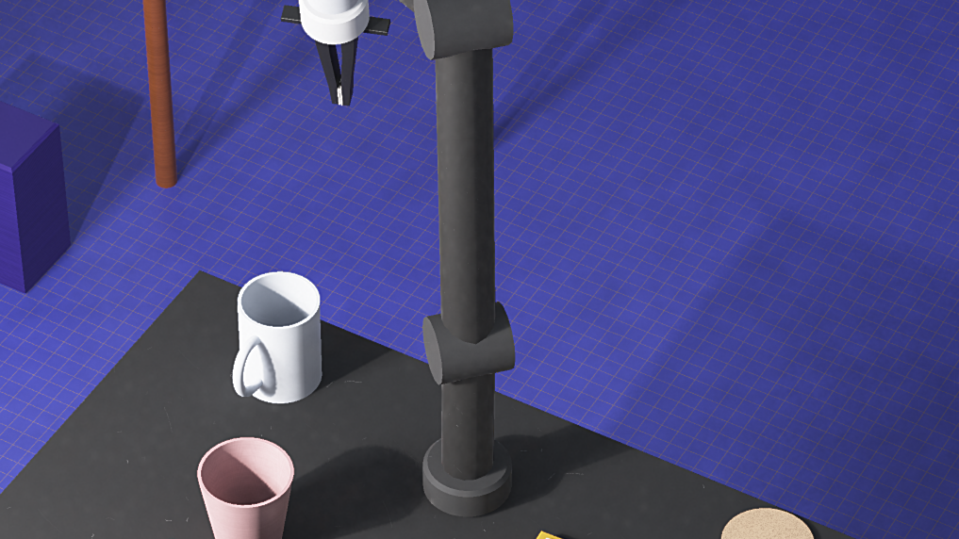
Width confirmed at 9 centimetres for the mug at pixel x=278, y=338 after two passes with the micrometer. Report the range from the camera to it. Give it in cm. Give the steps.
Actual span ≈ 9.0 cm (given)
Opposite edges: (239, 337), (320, 337)
Span in pixels = 320 - 239 = 81 px
Focal length ≈ 3700 px
Depth = focal length × actual span / span in pixels = 3700 × 9.0 / 81 = 411.1 cm
